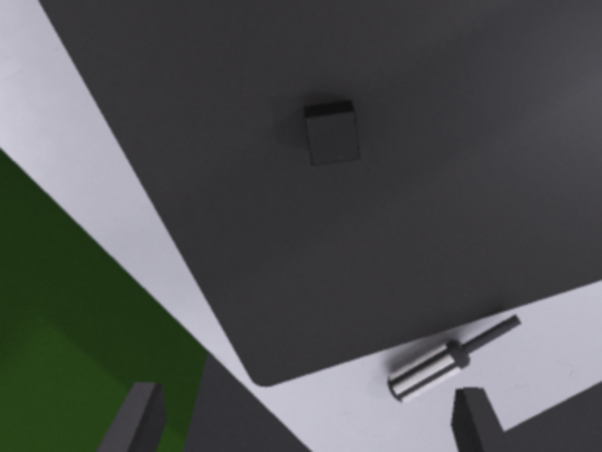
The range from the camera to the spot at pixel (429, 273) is 445 mm.
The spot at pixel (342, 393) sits 499 mm from the camera.
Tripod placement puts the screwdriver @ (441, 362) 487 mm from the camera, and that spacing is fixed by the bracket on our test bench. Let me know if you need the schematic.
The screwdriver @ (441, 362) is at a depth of 487 mm.
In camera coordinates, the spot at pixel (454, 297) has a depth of 488 mm.
